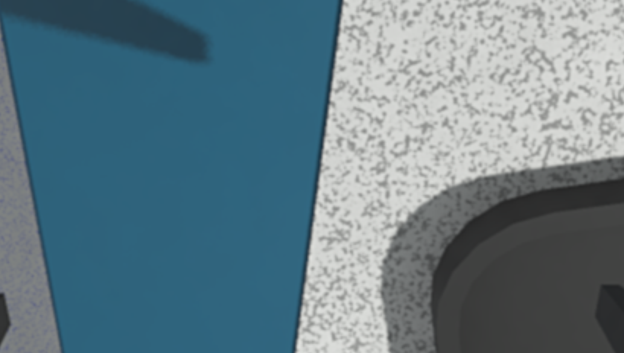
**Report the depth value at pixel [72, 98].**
18.3 centimeters

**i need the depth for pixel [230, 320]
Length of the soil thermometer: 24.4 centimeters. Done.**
20.9 centimeters

